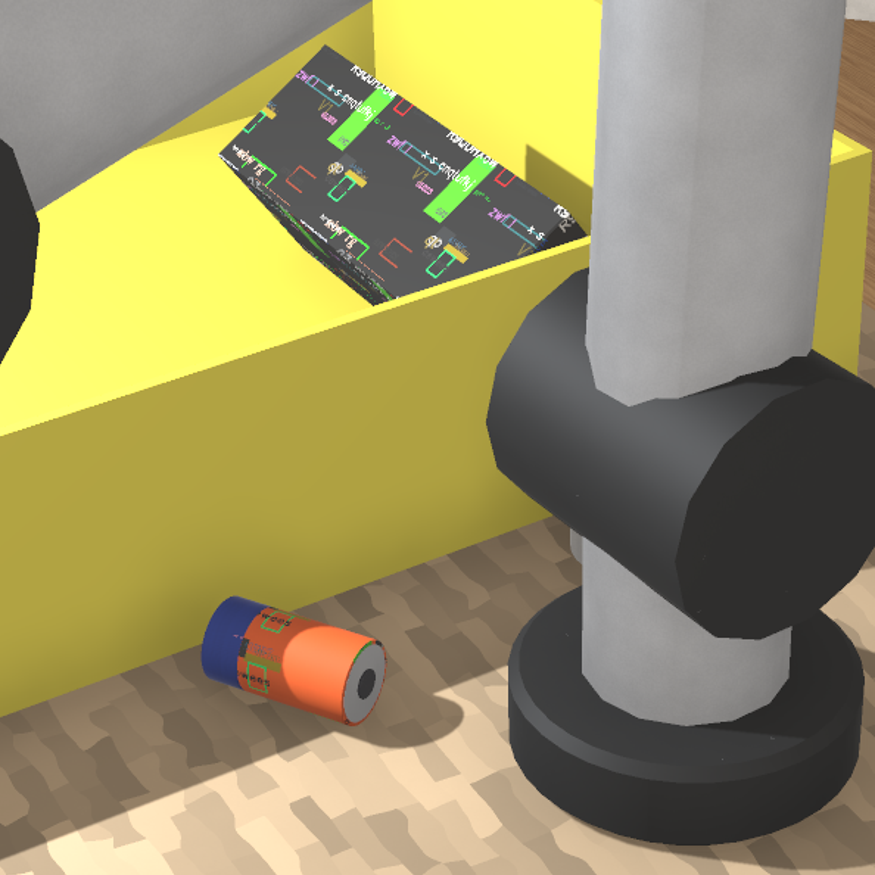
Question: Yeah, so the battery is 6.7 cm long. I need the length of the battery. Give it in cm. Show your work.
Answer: Real span ≈ 6.7 cm, as given
There's nothing to calculate: the length is 6.7 cm.
